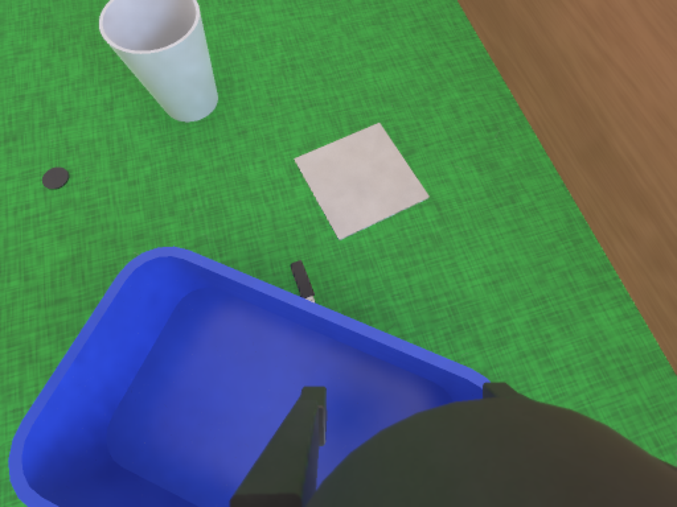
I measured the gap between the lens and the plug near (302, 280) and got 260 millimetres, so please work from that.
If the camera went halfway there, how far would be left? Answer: It works out to 130 millimetres.
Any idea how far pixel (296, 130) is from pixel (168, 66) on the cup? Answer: It comes to 102 millimetres.
